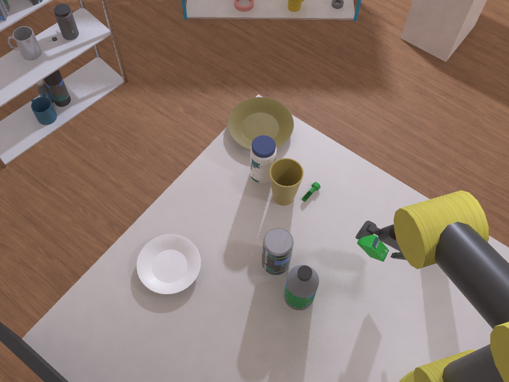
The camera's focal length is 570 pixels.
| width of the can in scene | 2.4 inches |
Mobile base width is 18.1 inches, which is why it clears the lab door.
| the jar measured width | 2.3 inches |
